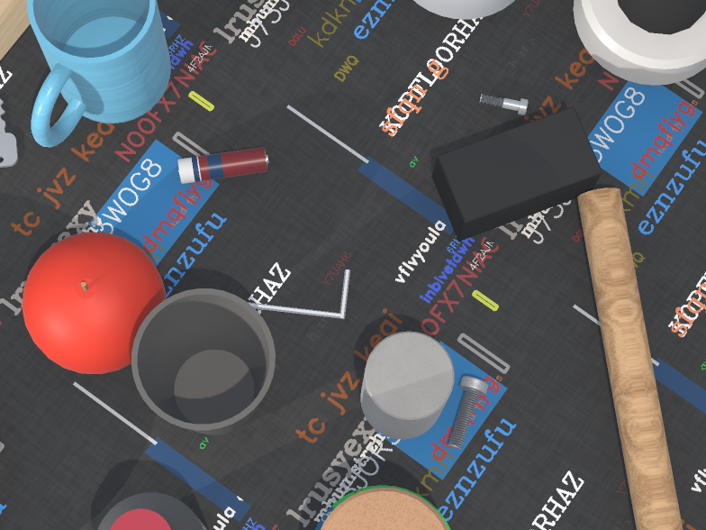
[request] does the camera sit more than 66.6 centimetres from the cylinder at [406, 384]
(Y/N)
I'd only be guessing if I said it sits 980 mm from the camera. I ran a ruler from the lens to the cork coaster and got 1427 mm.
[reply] Y
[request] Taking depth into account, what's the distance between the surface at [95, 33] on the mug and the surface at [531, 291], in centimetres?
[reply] About 29.5 centimetres
